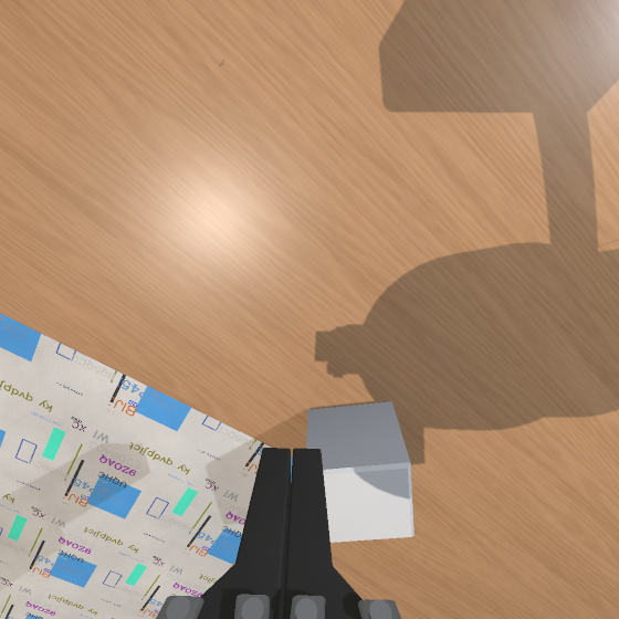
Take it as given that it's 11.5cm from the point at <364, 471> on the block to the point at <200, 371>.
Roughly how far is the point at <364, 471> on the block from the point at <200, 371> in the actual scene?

11.5cm

